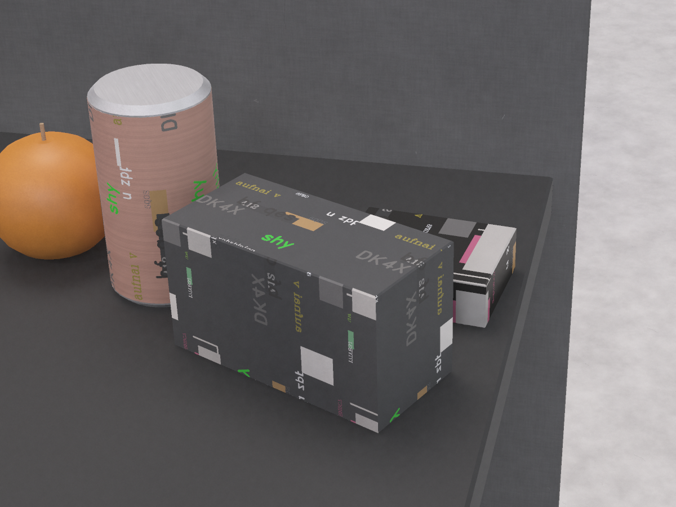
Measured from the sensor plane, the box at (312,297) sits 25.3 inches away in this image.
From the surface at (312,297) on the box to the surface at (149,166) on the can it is 5.1 inches.
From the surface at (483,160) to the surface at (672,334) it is 48.6 inches.
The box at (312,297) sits 25.3 inches from the camera.
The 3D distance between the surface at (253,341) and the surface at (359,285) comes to 3.3 inches.
